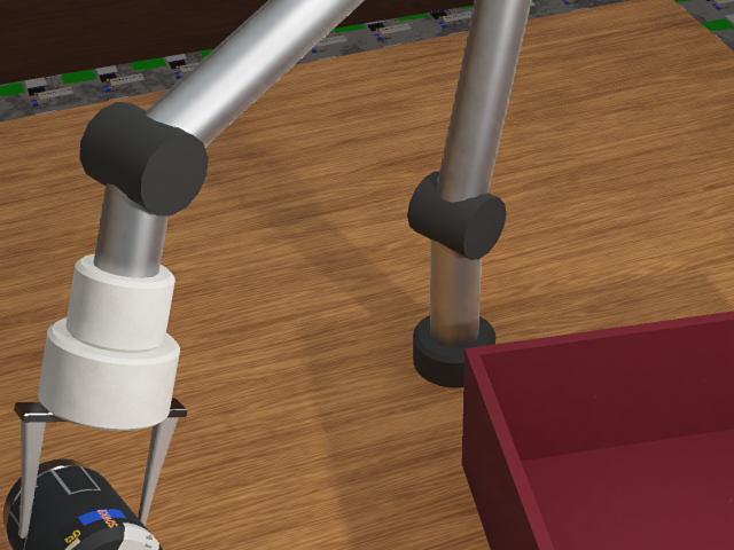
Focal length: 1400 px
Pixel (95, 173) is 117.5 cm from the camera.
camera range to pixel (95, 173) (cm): 117.5
